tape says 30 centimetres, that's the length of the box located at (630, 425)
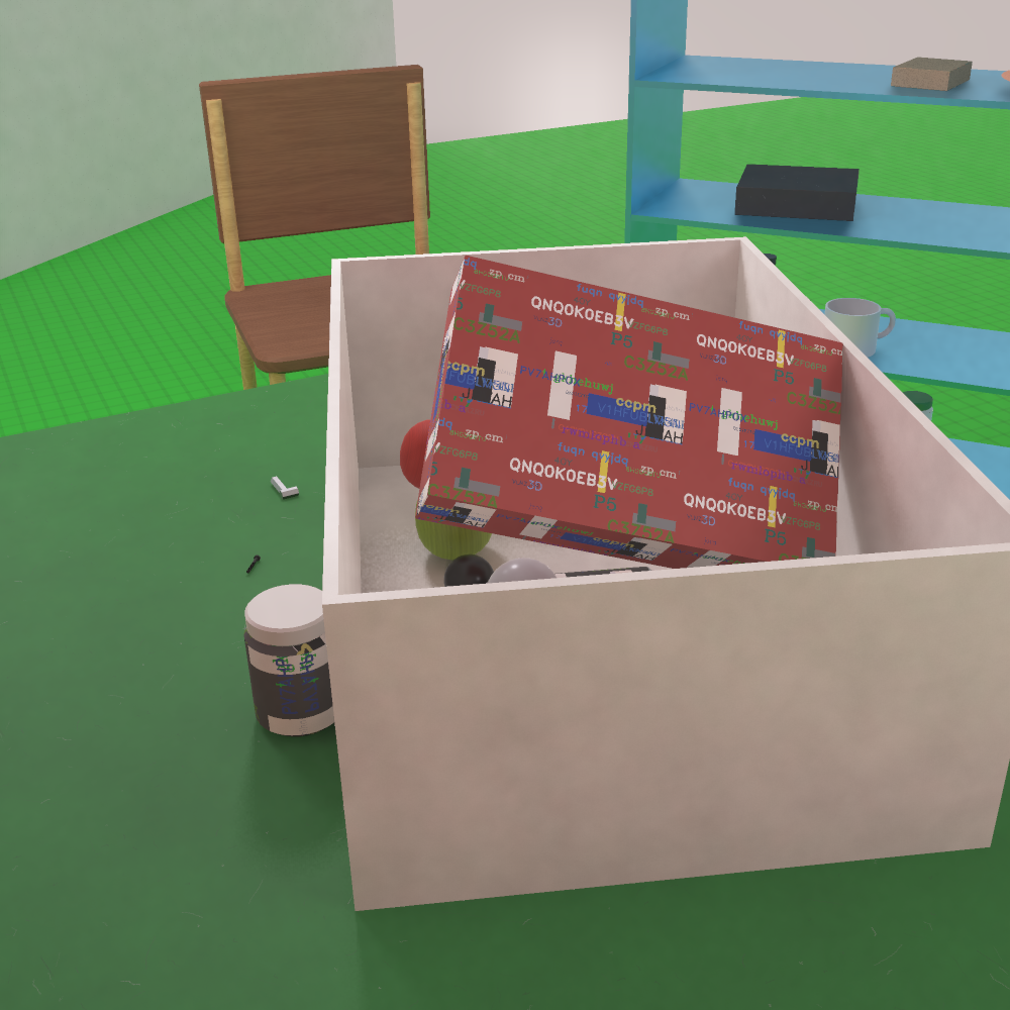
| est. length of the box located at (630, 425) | 30 centimetres |
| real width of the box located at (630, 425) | 19.3 centimetres |
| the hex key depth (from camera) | 120.4 centimetres |
